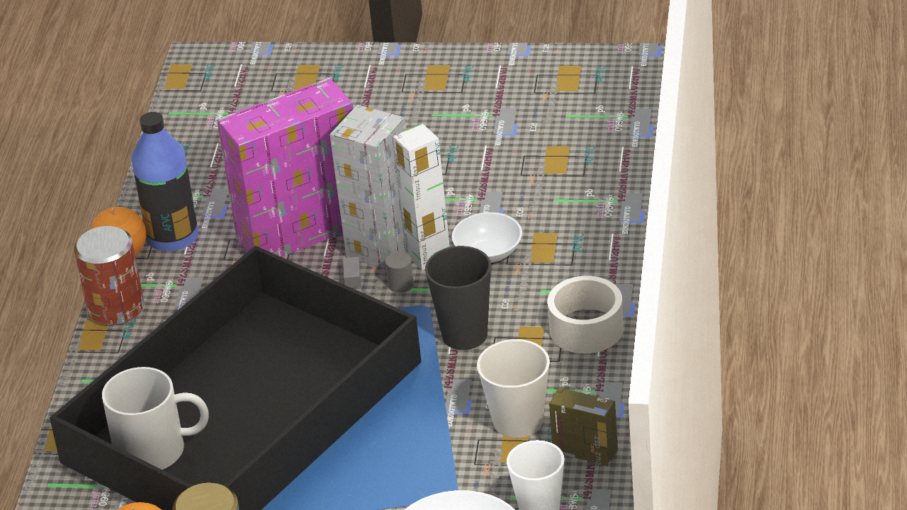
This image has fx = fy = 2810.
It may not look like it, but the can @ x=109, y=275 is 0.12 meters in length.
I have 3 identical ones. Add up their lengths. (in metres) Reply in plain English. That would be 0.36 meters.
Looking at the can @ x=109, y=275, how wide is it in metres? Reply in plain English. 0.07 meters wide.
